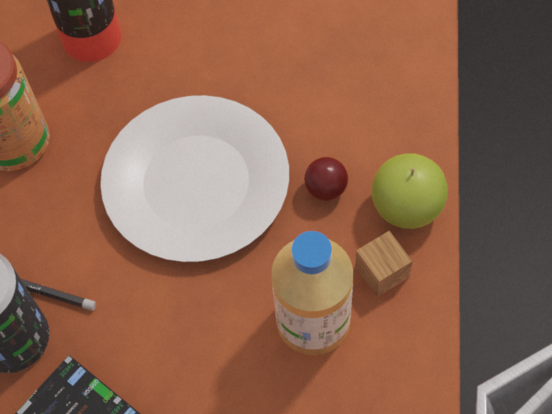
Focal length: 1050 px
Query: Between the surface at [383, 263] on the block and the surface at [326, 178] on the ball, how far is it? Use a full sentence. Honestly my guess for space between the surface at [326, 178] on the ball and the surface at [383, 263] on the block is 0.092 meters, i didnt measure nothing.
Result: Measured point to point, the surface at [326, 178] on the ball and the surface at [383, 263] on the block are 0.095 meters apart.
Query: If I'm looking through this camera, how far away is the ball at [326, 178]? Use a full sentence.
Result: The distance from the camera to the ball at [326, 178] is 0.937 meters.
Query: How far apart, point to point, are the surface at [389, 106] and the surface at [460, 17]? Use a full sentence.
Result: The straight-line distance between the surface at [389, 106] and the surface at [460, 17] is 1.082 meters.
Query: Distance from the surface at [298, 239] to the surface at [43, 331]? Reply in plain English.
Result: Straight-line distance, the surface at [43, 331] to the surface at [298, 239]: 0.254 meters.
